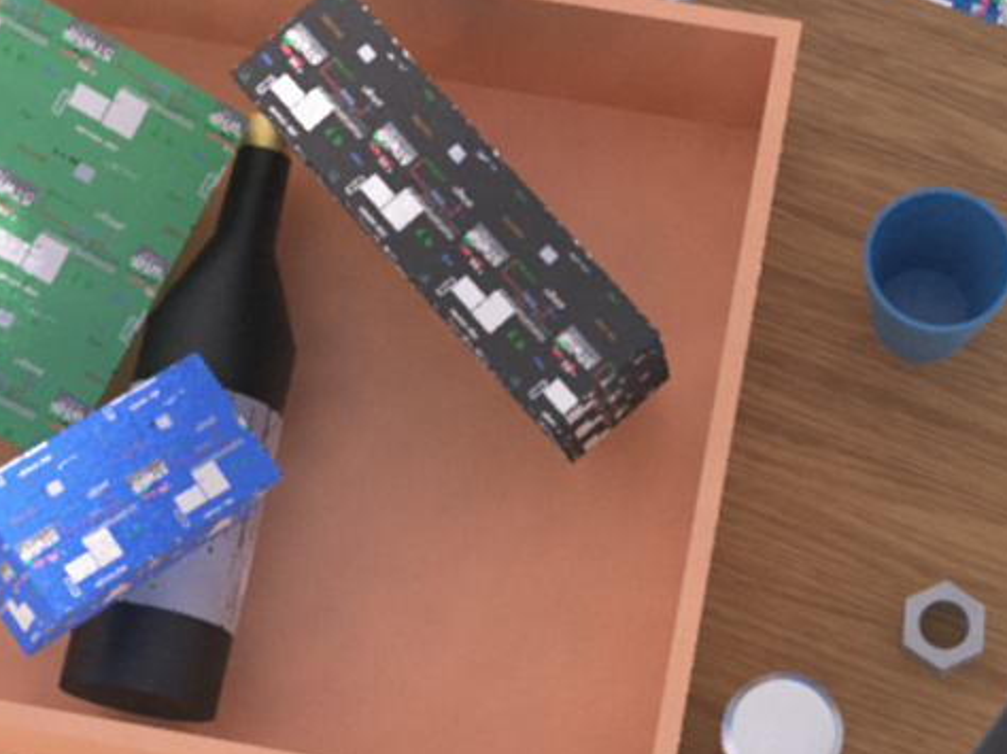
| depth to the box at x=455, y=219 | 118.3 centimeters. |
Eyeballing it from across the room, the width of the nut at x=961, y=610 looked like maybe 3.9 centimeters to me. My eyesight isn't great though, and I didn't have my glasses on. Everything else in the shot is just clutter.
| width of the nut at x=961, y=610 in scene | 4.3 centimeters. |
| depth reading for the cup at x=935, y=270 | 137.4 centimeters. |
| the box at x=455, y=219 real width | 6.6 centimeters. |
